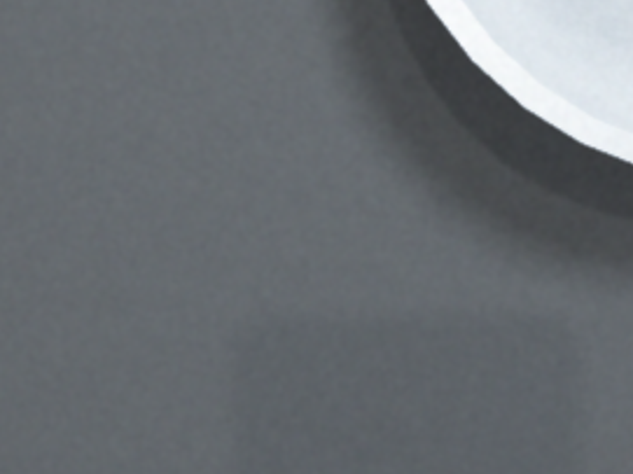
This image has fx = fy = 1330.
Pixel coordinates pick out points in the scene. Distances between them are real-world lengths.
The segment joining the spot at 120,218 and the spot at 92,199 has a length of 0.2 inches.
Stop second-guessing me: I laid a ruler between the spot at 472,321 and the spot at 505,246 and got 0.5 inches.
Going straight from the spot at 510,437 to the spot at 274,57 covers 2.7 inches.
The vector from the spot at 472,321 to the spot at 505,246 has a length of 0.5 inches.
